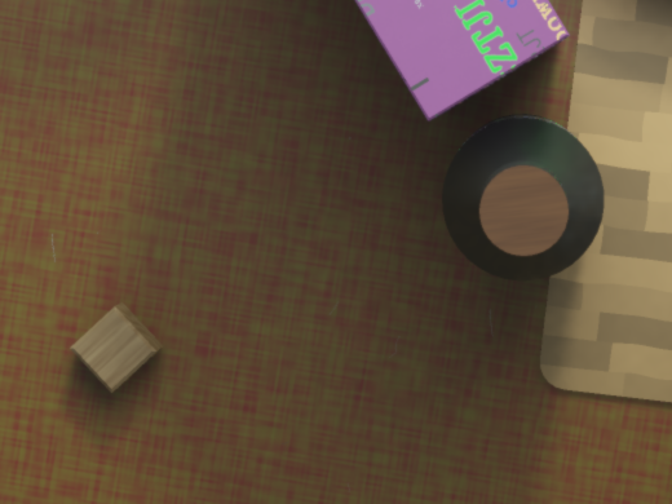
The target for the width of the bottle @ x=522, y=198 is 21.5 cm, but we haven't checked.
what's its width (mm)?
59

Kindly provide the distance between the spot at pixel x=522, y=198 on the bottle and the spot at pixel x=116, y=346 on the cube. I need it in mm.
275

